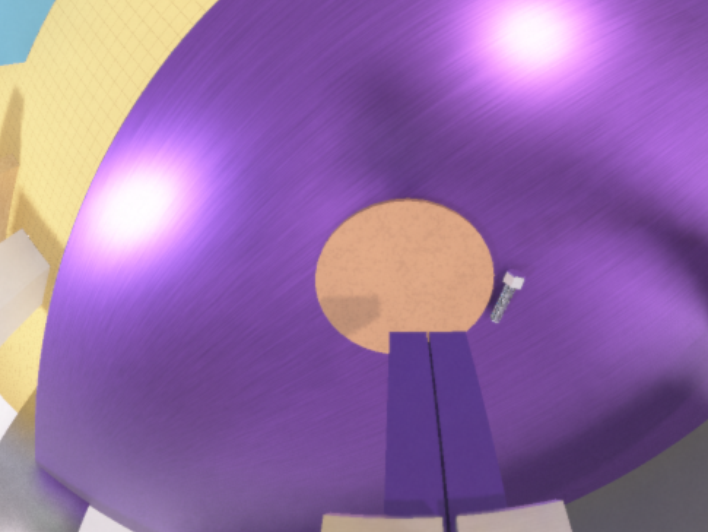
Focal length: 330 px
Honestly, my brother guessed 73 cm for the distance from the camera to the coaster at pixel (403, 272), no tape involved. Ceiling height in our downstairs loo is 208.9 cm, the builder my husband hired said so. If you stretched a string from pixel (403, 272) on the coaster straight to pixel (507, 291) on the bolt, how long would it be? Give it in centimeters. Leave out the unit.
5.2
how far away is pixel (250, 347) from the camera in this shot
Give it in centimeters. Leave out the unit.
18.8
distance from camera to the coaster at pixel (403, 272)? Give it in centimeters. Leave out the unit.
15.1
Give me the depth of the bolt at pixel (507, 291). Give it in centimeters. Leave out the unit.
14.8
